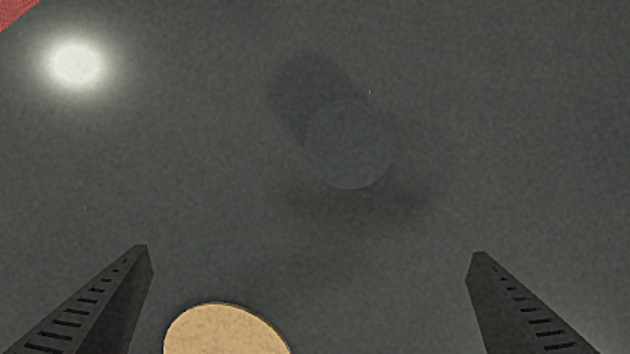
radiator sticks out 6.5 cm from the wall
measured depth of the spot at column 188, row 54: 23 cm.
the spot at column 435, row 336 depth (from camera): 23 cm.
